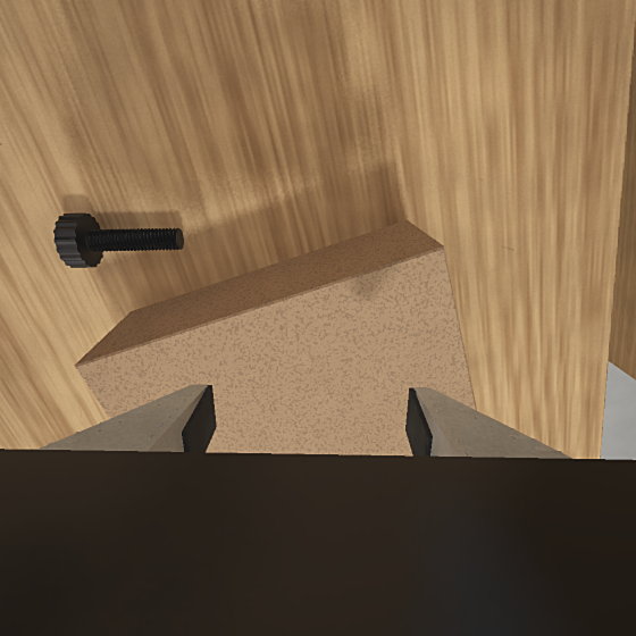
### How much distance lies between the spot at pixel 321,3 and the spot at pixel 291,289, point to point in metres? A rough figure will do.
0.11 meters

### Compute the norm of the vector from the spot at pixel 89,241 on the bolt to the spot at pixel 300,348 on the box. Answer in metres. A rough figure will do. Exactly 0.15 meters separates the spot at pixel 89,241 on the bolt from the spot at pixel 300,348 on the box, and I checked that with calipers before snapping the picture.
0.15 meters

